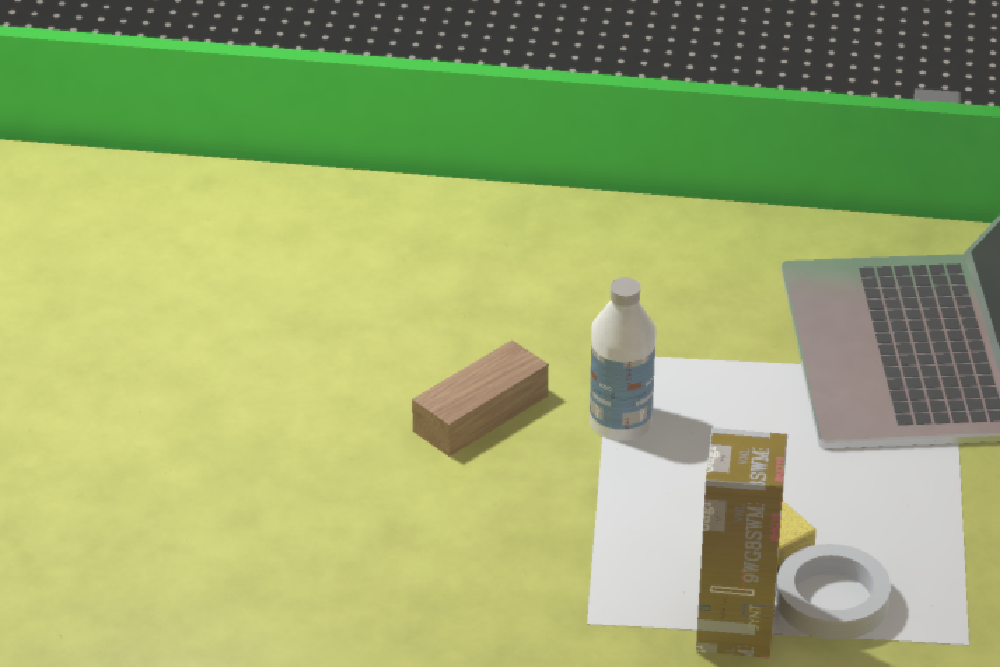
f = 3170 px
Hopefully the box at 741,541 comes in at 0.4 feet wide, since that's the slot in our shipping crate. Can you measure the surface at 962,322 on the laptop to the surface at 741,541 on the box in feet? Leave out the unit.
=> 1.9
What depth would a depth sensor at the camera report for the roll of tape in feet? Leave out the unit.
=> 9.8
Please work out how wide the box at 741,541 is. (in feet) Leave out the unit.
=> 0.2
